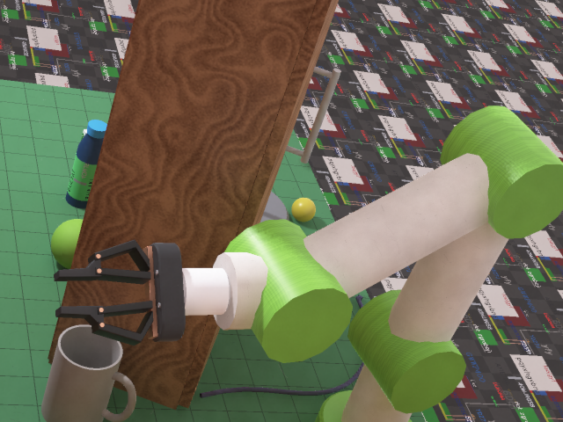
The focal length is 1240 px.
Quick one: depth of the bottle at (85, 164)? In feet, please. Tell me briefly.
6.1 ft from the camera.
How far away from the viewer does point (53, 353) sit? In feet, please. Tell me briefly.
Point (53, 353) sits about 5.2 ft away.
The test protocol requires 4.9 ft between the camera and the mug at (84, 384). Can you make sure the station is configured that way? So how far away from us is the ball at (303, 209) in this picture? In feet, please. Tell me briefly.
It's about 6.6 ft away.
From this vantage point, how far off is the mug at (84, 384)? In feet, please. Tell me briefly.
It's about 4.8 ft away.
